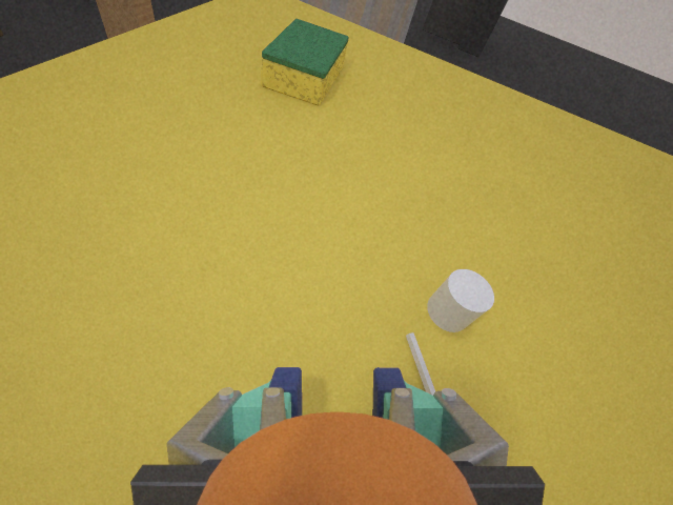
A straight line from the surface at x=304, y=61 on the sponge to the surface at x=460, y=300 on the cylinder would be 23.9 cm long.
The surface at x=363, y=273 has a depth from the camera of 20.9 cm.
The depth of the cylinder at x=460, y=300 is 17.7 cm.
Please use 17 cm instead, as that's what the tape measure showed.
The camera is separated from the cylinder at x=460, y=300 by 17 cm.
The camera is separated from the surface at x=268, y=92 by 29.4 cm.
